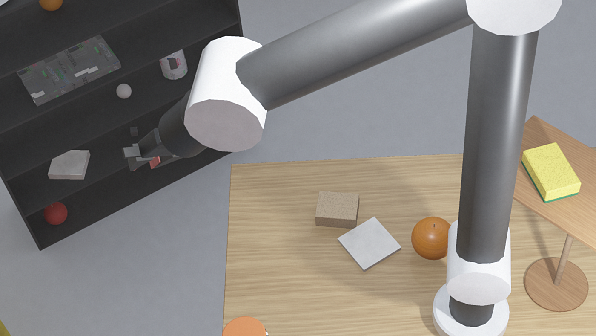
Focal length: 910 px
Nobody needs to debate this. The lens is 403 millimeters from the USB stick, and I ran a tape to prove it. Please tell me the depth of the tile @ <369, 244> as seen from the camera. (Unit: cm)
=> About 170.2cm.
